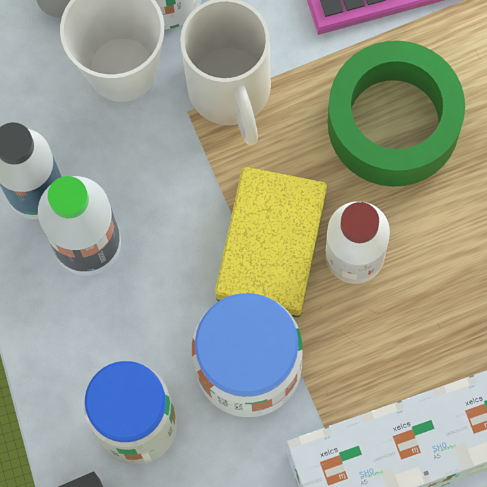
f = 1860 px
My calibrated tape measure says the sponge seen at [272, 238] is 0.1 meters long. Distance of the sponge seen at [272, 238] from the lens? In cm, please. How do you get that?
True span ≈ 10.0 cm (from the question)
Edge pixels: (259, 294), (284, 174)
Apparent span = √((284 − 259)² + (294 − 174)²) = 123 px
Depth = focal length × true span / apparent span = 1860 × 10.0 / 123 = 151.2 cm
